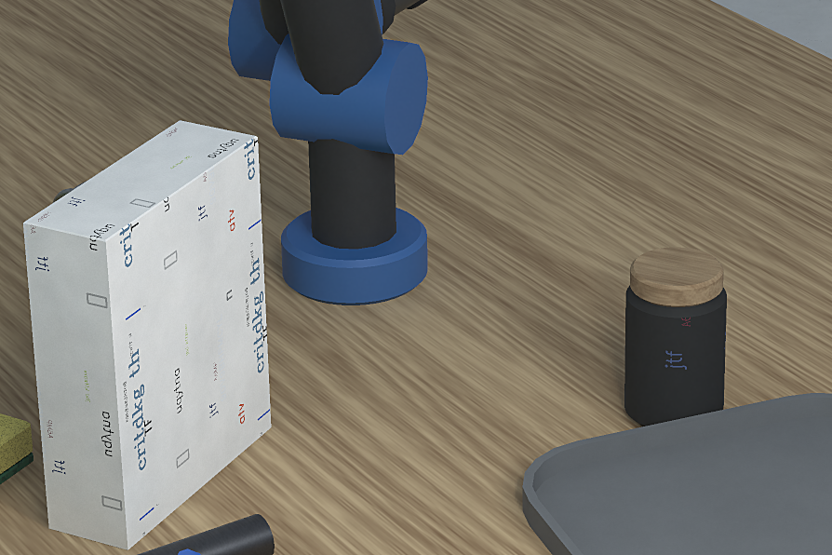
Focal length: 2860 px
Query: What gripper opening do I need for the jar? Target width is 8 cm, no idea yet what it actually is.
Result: 6 cm wide.
